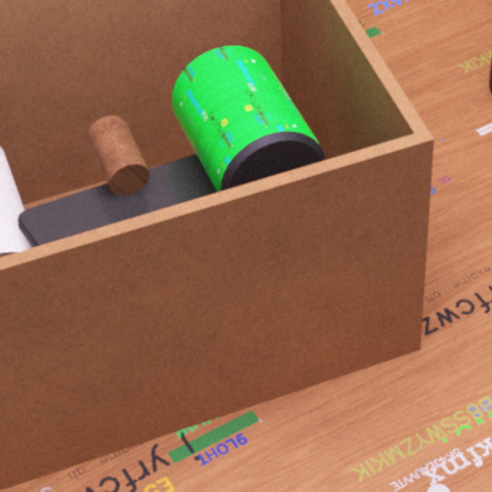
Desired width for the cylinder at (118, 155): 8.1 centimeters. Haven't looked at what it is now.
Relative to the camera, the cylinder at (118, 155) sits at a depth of 111.2 centimeters.
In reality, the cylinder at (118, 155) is 2.7 centimeters wide.
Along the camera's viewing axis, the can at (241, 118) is 108.5 centimeters out.
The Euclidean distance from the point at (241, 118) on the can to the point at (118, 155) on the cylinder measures 9.1 centimeters.
